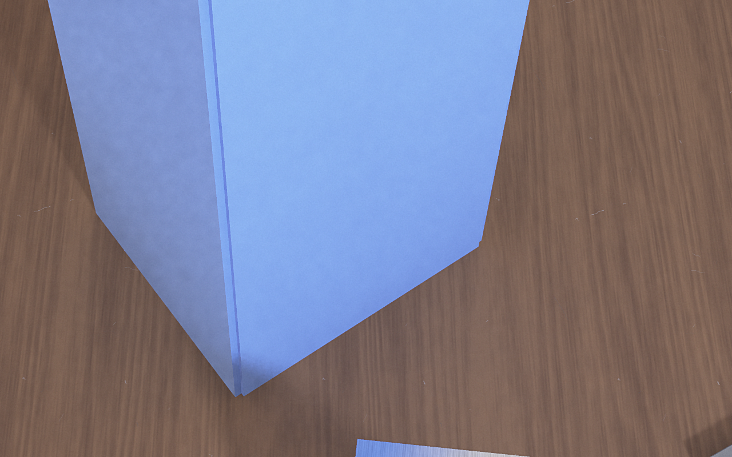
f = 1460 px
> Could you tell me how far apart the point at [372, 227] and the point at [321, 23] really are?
0.287 meters
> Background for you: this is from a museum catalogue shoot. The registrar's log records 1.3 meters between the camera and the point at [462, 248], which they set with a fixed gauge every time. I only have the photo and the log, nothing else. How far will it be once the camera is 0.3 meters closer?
1 meter
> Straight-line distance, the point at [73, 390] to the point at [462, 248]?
0.36 meters
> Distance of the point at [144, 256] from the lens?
1.246 meters
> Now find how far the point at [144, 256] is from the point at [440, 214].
0.255 meters
